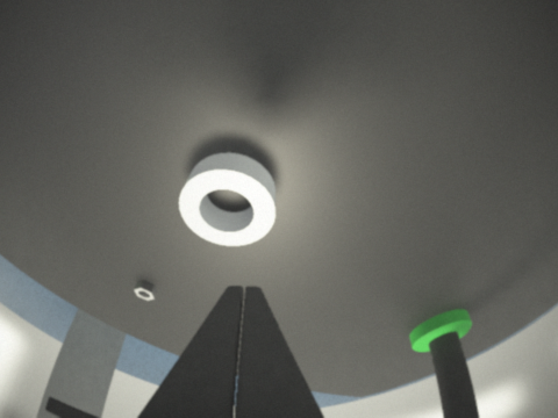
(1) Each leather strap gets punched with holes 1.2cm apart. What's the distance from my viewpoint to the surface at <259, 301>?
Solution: The depth of the surface at <259, 301> is 9.7cm.
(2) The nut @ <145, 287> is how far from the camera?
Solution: The distance between the lens and the nut @ <145, 287> is 22.4cm.
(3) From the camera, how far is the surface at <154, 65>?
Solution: The camera is separated from the surface at <154, 65> by 11.2cm.
